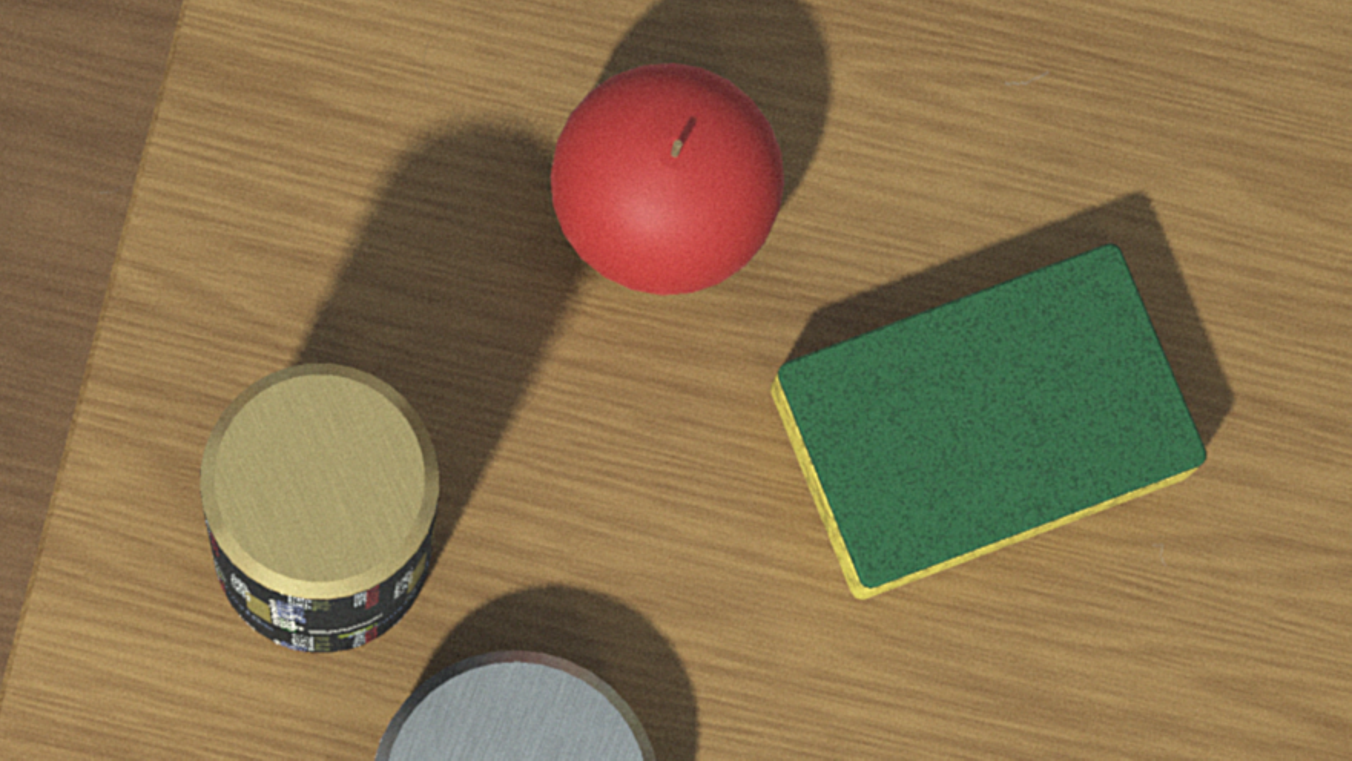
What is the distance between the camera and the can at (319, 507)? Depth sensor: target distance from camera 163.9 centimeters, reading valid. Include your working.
Depth = 163.9 cm (from the question)
No estimate is needed, so the answer is 163.9 cm.
